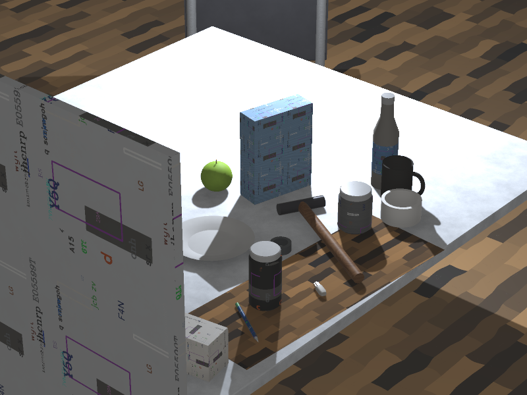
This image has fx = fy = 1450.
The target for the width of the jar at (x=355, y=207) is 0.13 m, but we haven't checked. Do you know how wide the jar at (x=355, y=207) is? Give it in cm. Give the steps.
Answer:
Distance ≈ 318.5 cm
Edge pixels: (337, 207), (372, 208)
Size in pixels = sqrt((372 - 337)^2 + (208 - 207)^2) = 35 px
Physical size = distance * size in pixels / focal length = 318.5 * 35 / 1450 = 7.7 cm
